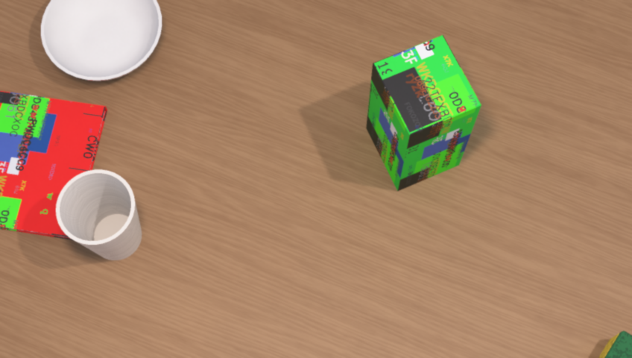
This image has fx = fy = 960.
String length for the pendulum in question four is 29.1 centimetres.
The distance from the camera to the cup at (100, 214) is 86.9 centimetres.
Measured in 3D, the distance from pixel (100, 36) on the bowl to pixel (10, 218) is 20.1 centimetres.
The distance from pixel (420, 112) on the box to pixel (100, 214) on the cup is 31 centimetres.
